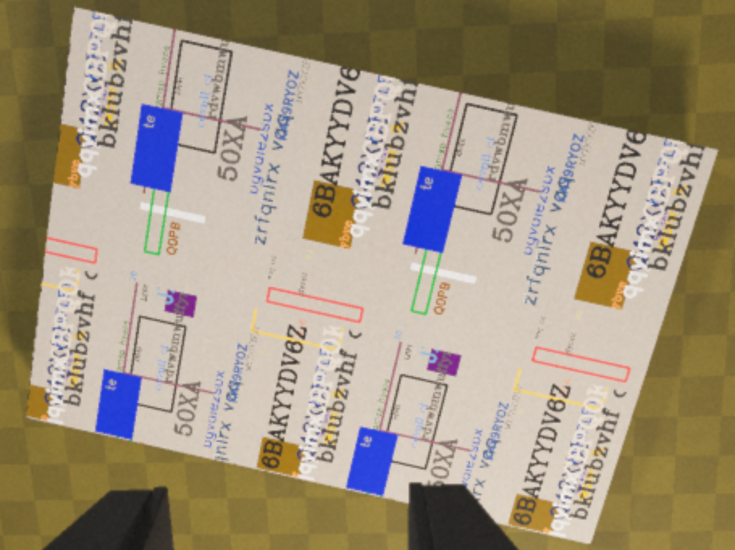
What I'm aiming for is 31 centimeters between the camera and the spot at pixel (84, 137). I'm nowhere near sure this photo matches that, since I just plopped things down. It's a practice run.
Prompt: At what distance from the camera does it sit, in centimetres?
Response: 25.4 centimeters

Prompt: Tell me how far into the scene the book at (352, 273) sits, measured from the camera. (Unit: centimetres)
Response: 25.8 centimeters

